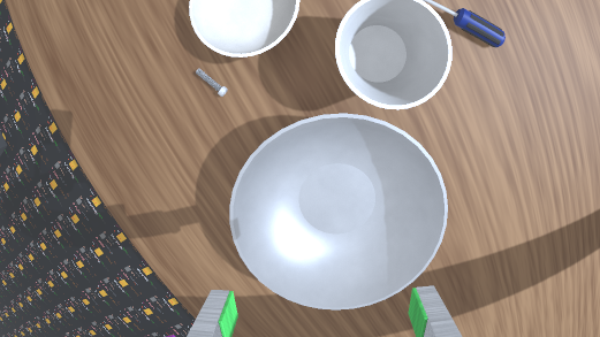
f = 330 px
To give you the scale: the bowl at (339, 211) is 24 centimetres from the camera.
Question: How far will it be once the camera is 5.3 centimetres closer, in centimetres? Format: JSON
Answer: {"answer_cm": 18.7}

